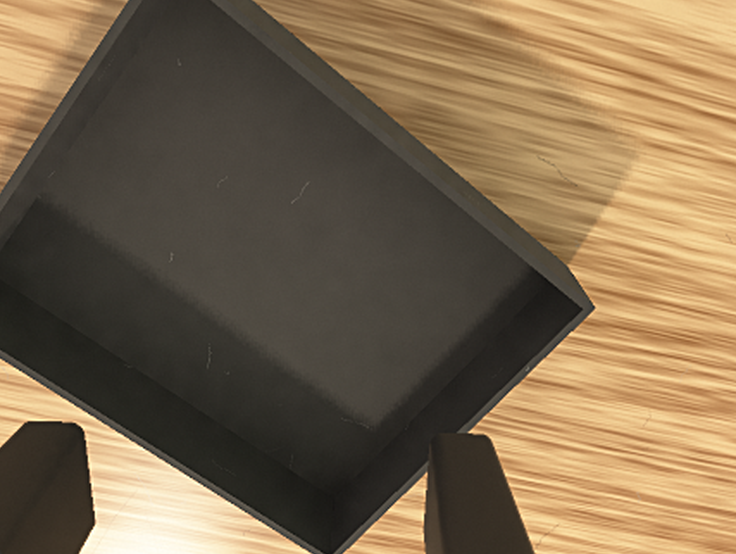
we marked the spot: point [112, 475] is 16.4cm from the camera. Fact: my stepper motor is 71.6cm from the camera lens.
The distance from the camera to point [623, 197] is 13.8cm.
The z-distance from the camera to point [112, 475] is 16.4cm.
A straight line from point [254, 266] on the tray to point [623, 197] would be 7.3cm long.
